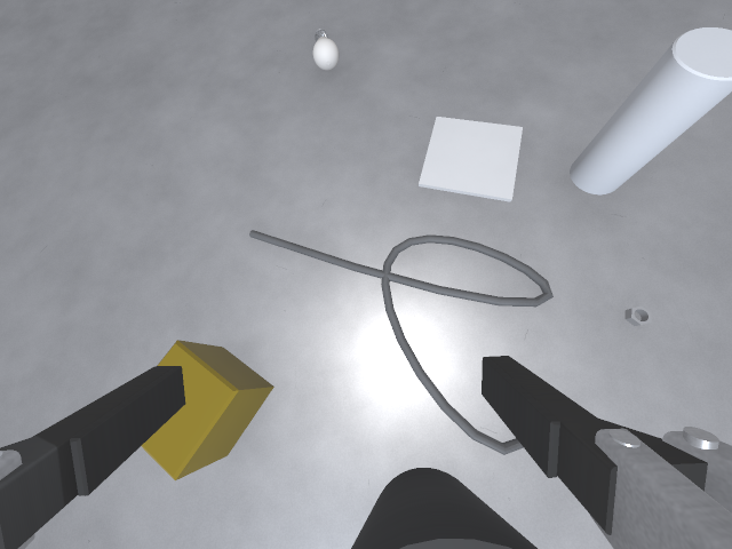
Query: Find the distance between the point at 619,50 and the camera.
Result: roughly 22.9 cm
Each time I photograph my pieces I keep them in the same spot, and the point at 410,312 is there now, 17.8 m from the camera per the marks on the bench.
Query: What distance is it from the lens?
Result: 17.8 m can't be right. It looks like about 17.8 cm.
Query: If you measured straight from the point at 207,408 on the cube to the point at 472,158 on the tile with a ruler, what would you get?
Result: roughly 22.2 cm
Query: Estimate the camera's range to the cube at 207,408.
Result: roughly 13 cm
